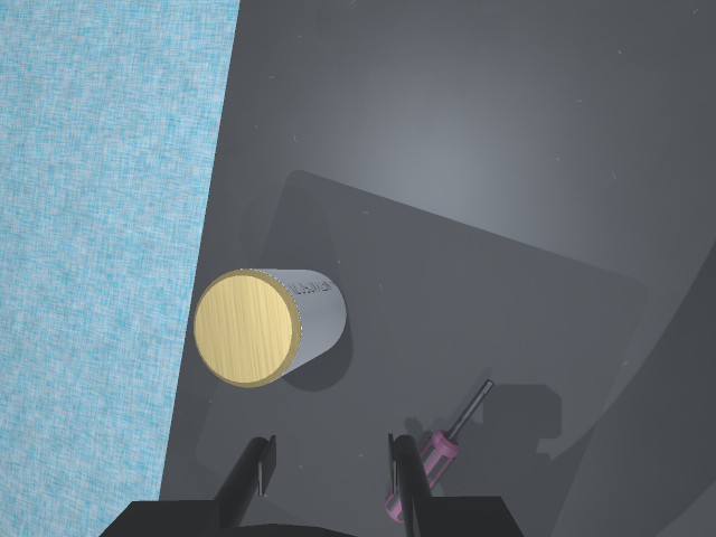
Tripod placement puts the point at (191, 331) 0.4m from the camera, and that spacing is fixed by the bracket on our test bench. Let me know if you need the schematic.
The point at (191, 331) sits 0.4m from the camera.
